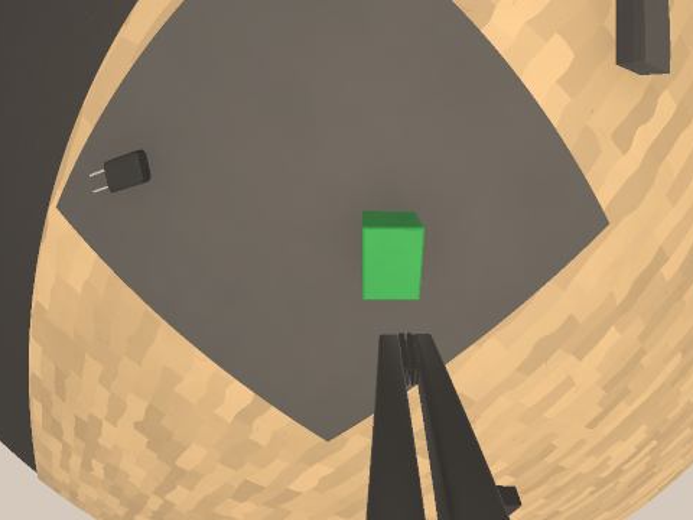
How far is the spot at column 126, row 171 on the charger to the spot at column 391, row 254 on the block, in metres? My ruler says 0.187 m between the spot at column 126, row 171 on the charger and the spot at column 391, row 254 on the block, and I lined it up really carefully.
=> 0.187
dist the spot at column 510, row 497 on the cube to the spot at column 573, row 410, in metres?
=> 0.143
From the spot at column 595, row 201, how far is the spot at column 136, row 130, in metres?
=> 0.343
